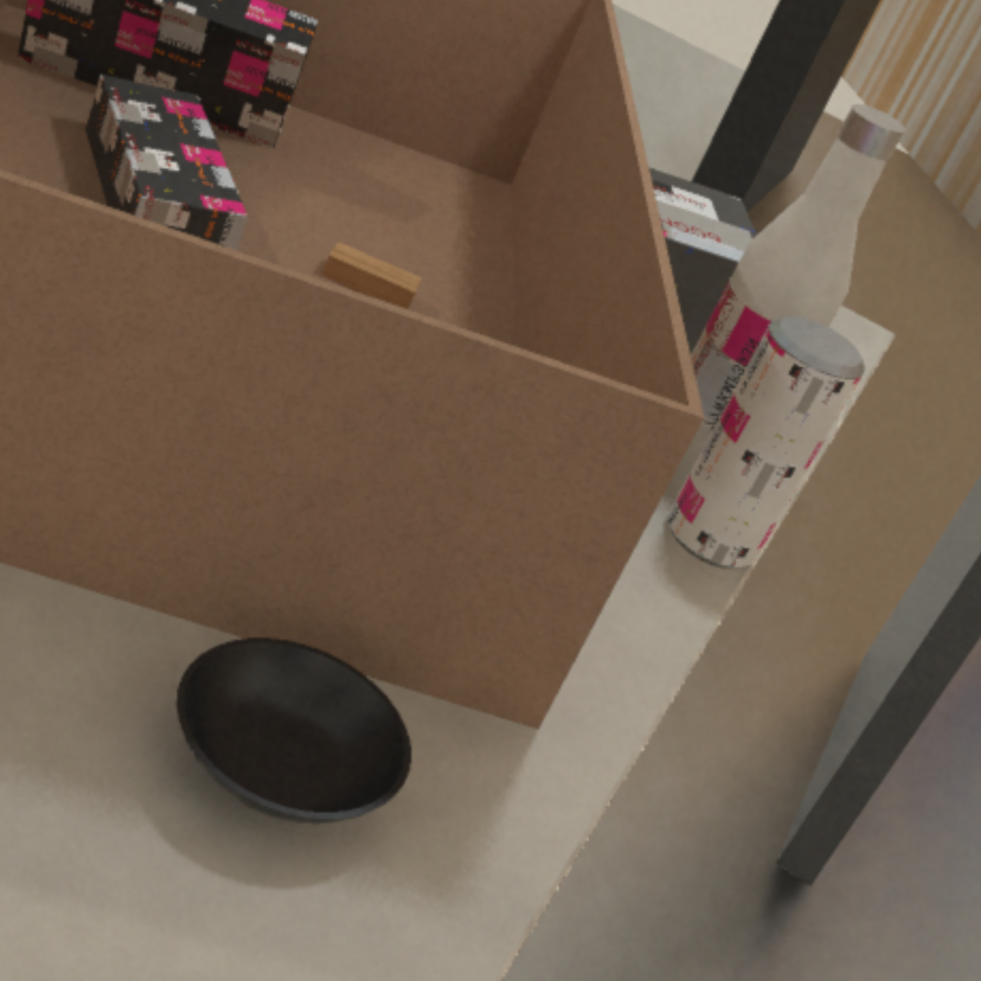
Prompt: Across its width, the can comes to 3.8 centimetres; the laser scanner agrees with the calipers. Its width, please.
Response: 3.8 centimetres.

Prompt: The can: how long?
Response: 10.7 centimetres.

